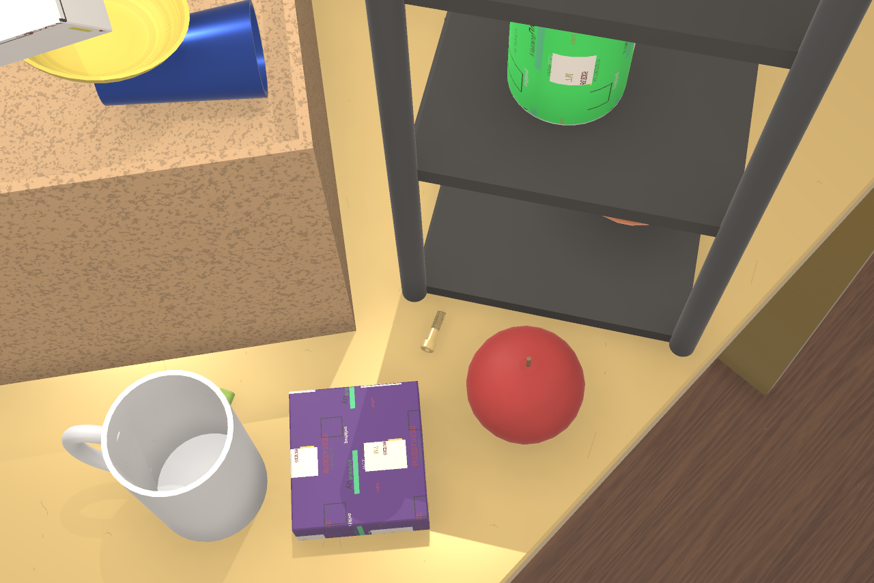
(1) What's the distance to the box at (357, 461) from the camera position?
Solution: 64 centimeters, roughly.
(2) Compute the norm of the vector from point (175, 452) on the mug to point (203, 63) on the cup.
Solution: 26.3 centimeters
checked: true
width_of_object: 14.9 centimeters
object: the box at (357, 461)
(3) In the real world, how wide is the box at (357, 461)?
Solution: It's 14.9 centimeters.
